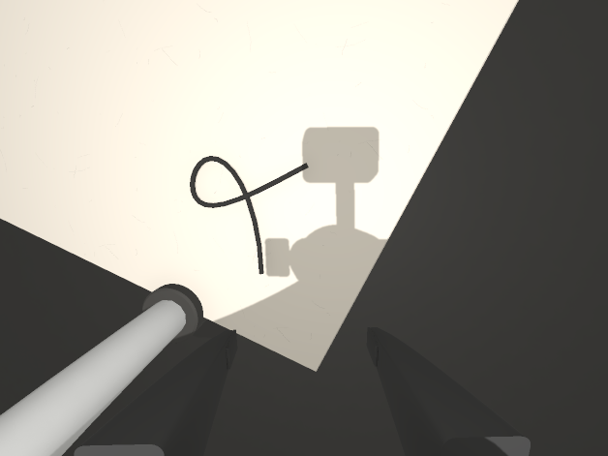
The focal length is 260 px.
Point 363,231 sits 35.3 cm from the camera.
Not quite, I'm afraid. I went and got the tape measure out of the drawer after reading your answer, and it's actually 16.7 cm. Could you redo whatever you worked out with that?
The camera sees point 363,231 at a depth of 16.7 cm.
